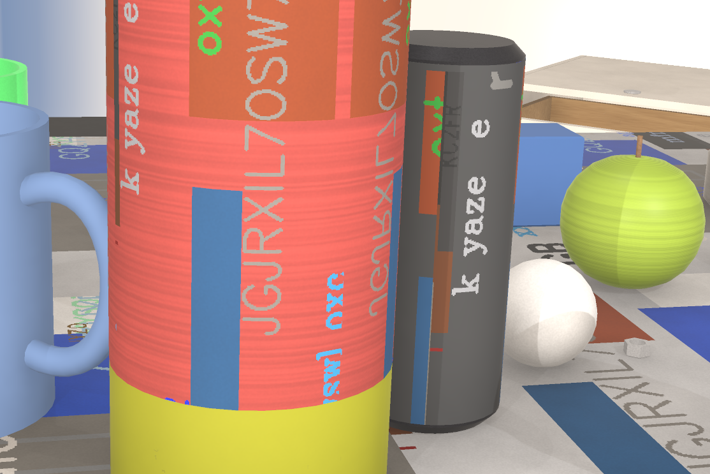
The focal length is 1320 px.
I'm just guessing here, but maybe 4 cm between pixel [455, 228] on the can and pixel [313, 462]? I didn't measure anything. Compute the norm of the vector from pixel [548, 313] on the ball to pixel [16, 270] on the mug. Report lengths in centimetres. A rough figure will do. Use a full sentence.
Measured point to point, pixel [548, 313] on the ball and pixel [16, 270] on the mug are 20 cm apart.
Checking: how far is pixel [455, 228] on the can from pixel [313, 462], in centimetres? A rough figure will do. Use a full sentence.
Between pixel [455, 228] on the can and pixel [313, 462], the distance is 10 cm.
